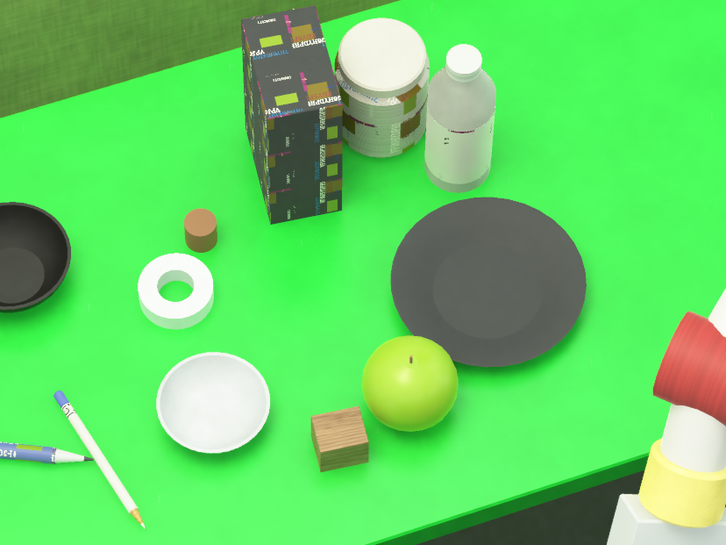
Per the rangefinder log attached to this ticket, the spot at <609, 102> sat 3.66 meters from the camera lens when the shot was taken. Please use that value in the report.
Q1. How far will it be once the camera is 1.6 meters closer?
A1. 2.06 meters

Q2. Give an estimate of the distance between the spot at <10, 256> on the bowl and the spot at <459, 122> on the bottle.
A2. 0.5 meters

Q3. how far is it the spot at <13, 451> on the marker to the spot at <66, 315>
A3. 0.18 meters

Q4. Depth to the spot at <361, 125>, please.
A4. 3.56 meters

